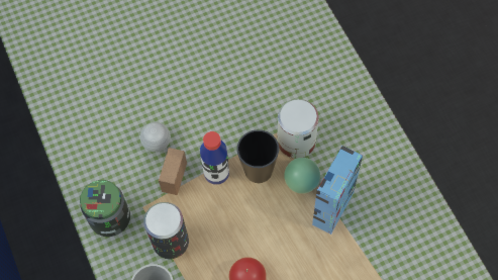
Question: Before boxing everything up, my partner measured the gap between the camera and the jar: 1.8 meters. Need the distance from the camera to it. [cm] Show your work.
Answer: Distance from the camera ≈ 180.0 cm (your figure)
No estimate is needed, so the answer is 180.0 cm.
